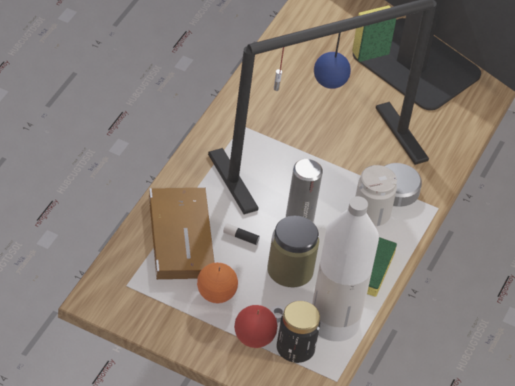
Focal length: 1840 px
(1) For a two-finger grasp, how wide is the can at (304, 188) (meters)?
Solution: 0.05 m
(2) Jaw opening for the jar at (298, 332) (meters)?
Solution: 0.06 m
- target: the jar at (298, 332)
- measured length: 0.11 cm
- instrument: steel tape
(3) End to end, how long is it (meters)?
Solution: 0.11 cm can't be right. It looks like about 0.11 m.
